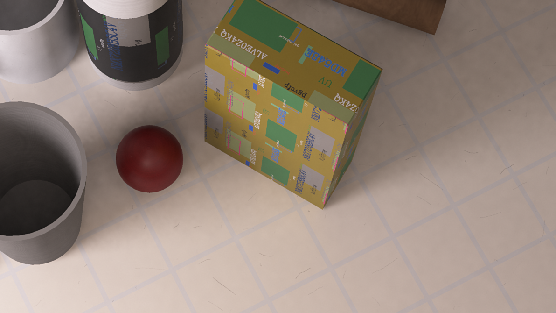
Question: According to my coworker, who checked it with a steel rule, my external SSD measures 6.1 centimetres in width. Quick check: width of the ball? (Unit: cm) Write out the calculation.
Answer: Depth ≈ 90.1 cm
Opposite edges: (125, 182), (173, 135)
Size in the image = √((173 − 125)² + (182 − 135)²) = 67 px
Focal length ≈ 1410 px
Real size = depth × size in the image ÷ focal length = 90.1 × 67 ÷ 1410 = 4.3 cm
